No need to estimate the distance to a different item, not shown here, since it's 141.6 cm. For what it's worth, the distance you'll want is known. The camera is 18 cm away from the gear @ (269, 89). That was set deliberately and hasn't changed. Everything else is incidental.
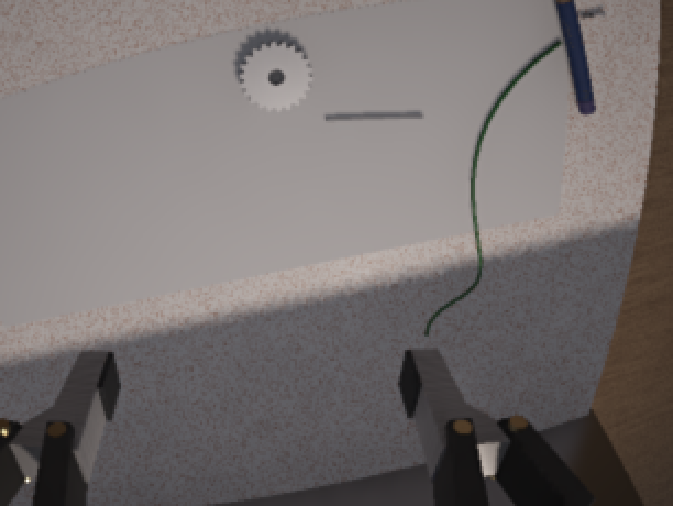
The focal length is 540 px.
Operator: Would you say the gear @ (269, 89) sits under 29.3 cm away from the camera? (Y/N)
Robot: Y
